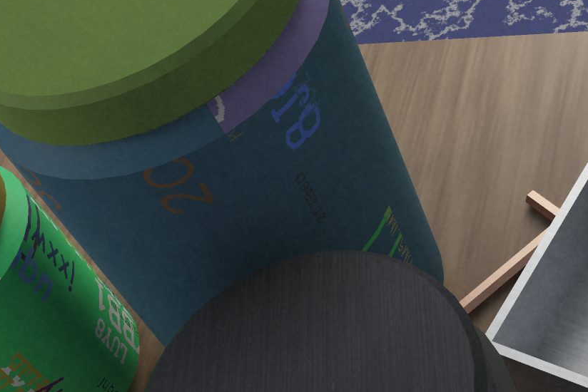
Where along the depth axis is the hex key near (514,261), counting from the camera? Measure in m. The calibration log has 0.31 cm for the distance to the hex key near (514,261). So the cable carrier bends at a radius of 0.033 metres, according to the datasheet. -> That 0.31 cm doesn't fit this picture. I'd estimate 0.313 metres.
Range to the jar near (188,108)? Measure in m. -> About 0.216 metres
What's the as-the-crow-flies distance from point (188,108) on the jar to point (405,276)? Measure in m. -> About 0.056 metres
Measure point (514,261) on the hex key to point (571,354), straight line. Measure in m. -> About 0.037 metres
